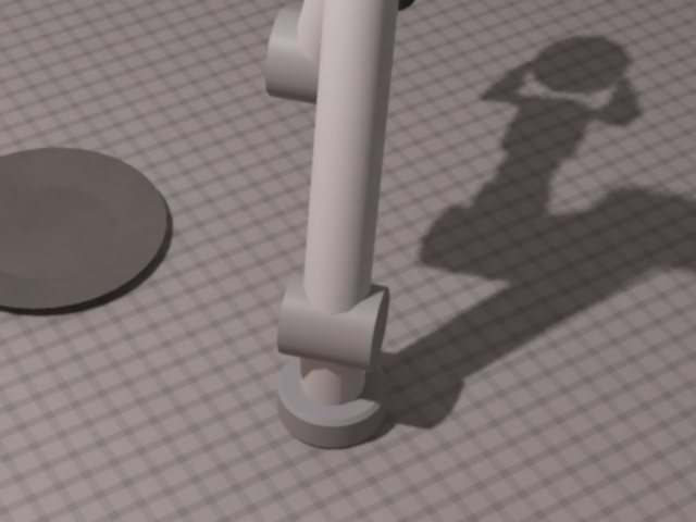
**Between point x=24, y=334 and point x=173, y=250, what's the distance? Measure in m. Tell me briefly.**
Around 0.17 m.

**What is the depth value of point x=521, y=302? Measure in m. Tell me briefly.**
Looks like 1.62 m.

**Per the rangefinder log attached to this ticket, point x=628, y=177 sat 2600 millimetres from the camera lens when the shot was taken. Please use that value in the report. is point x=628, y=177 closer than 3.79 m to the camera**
yes

